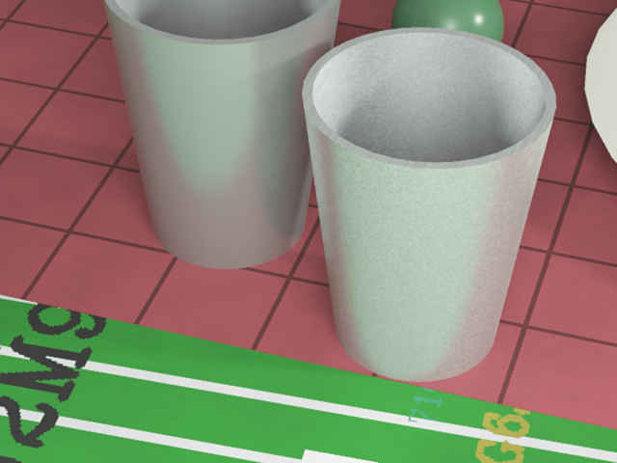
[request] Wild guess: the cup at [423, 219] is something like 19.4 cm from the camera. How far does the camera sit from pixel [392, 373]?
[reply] 54.7 cm
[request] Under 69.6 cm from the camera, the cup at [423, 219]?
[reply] yes
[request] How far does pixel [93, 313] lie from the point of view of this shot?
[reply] 57.1 cm
